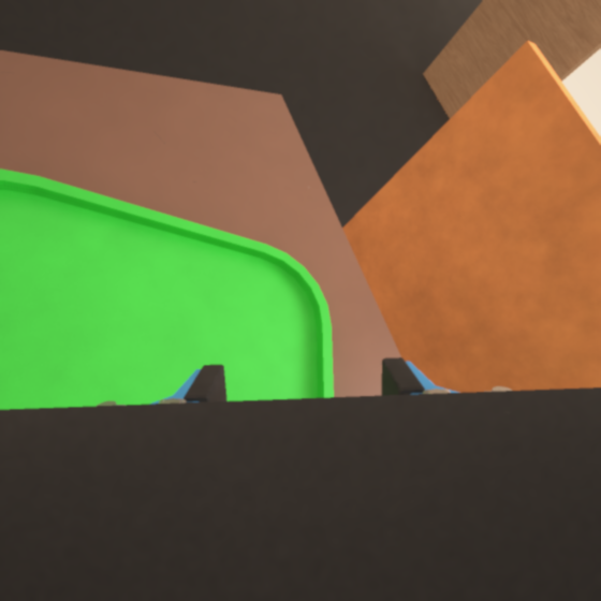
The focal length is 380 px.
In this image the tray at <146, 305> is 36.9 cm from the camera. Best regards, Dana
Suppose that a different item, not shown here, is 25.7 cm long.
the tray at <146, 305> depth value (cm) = 36.9
